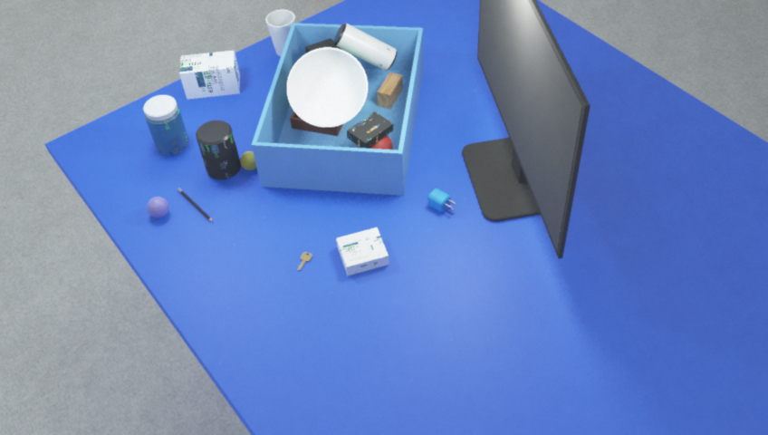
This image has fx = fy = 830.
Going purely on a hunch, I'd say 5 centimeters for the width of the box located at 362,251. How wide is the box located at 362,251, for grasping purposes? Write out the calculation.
Depth ≈ 156.7 cm
Opposite edges: (341, 257), (383, 245)
Size in the image = √((383 − 341)² + (257 − 245)²) = 44 px
Physical size = depth × size in the image ÷ focal length = 156.7 × 44 ÷ 830 = 8.3 cm
